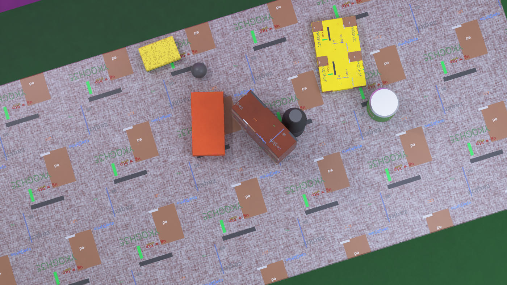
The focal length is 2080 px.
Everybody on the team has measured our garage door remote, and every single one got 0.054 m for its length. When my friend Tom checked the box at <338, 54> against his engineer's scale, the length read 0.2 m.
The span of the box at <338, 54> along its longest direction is 0.2 m.
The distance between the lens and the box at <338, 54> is 5.8 m.
